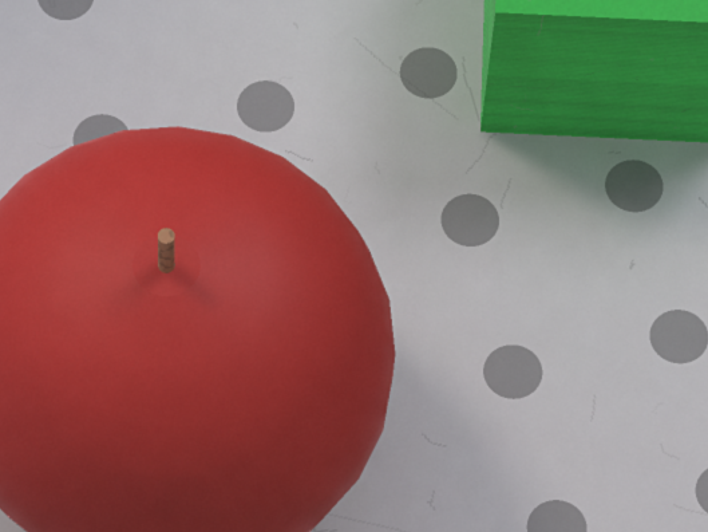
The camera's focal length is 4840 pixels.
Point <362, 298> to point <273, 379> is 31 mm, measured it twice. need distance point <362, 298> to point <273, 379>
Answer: 31 mm.
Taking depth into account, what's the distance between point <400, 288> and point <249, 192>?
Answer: Roughly 90 mm.
